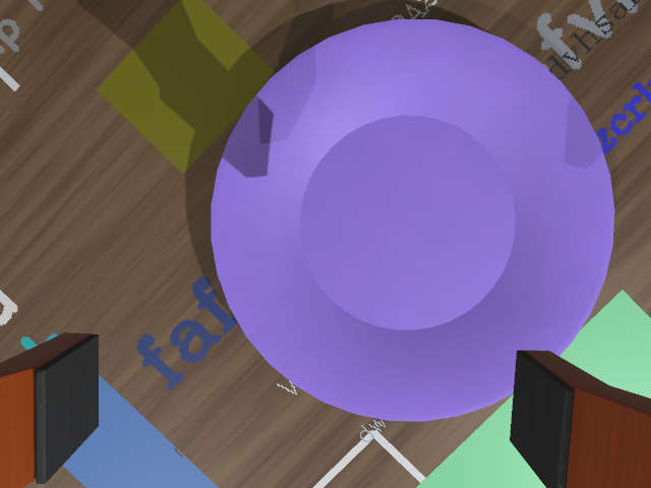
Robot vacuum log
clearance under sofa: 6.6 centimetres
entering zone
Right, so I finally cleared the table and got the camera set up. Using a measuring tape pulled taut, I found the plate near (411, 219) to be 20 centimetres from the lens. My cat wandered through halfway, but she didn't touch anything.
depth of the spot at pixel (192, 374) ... 20.9 centimetres
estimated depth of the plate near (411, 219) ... 20 centimetres
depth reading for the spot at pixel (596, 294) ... 19 centimetres
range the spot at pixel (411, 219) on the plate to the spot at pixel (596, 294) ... 6.9 centimetres
